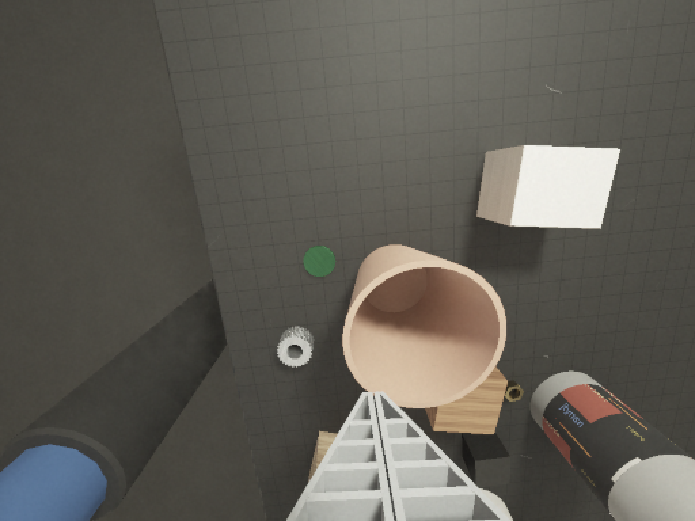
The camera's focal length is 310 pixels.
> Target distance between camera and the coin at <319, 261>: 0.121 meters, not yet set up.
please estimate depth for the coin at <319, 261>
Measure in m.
Its depth is about 0.204 meters.
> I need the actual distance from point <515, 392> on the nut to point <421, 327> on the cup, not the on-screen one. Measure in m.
0.111 meters
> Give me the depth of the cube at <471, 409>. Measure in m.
0.192 meters.
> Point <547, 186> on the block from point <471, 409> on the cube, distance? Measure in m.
0.138 meters or so.
